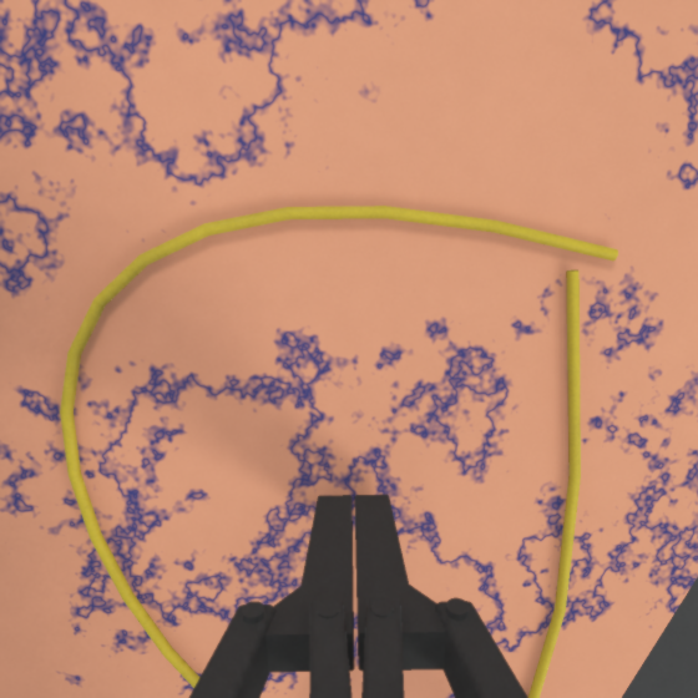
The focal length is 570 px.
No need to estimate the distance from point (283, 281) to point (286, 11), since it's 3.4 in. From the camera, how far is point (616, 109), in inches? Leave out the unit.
7.7

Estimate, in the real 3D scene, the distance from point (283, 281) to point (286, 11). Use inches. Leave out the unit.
3.4

